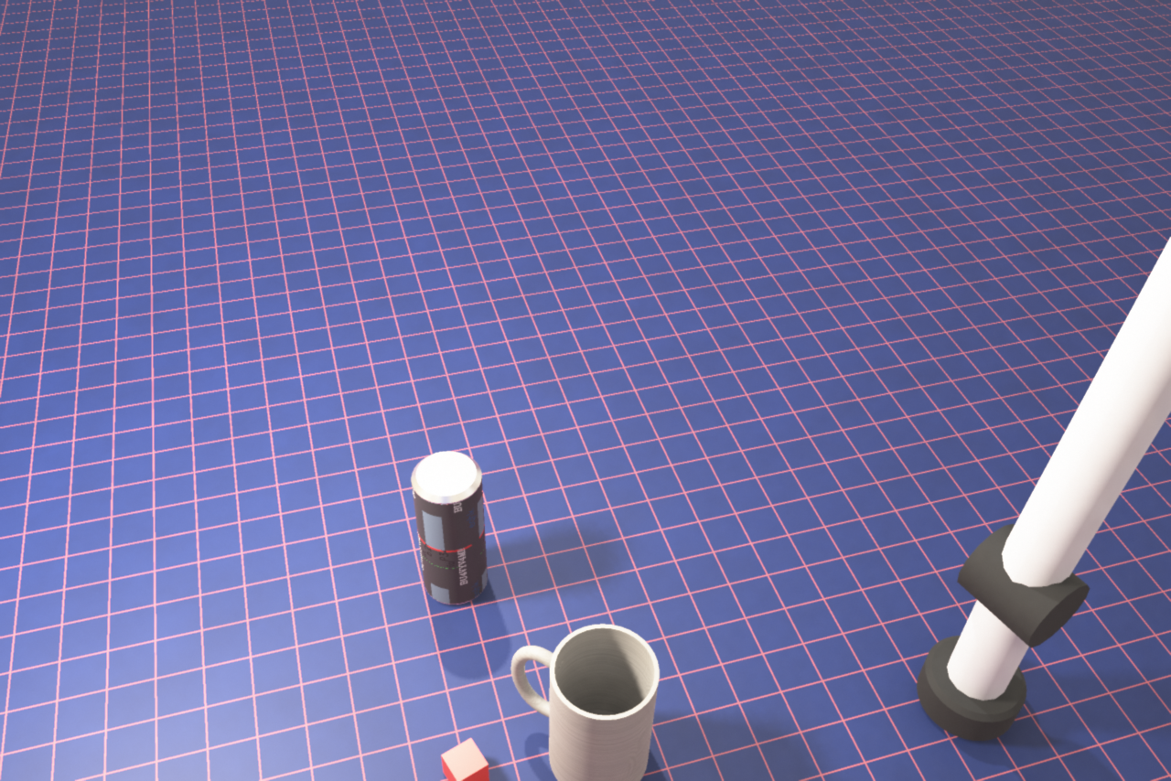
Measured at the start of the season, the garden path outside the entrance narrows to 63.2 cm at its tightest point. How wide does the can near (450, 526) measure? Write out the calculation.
Depth ≈ 82.6 cm
Edges: (417, 530), (484, 526)
Size in the image = sqrt((484 - 417)^2 + (530 - 526)^2) = 67 px
Focal length ≈ 1070 px
Physical size = depth * size in the image / focal length = 82.6 * 67 / 1070 = 5.2 cm
